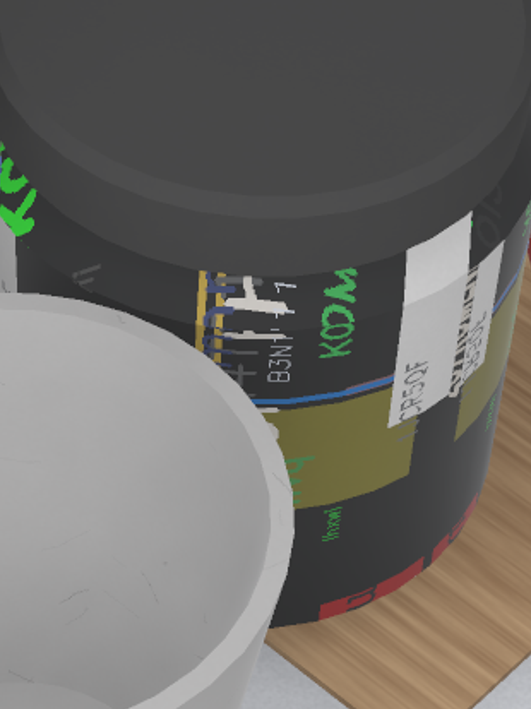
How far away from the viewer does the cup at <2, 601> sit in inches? 15.5 inches.
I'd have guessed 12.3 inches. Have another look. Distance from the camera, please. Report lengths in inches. 15.5 inches.
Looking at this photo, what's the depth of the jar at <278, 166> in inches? 13.8 inches.
